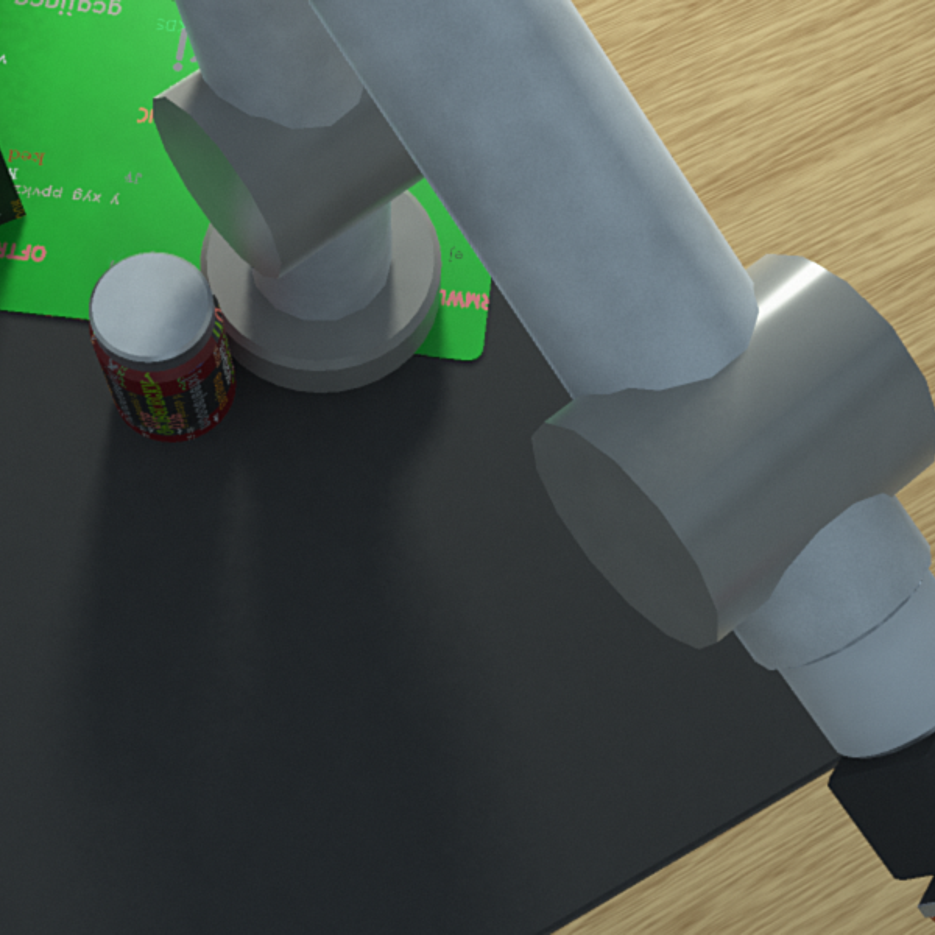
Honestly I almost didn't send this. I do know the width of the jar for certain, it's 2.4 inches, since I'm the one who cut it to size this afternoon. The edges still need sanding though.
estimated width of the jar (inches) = 2.4
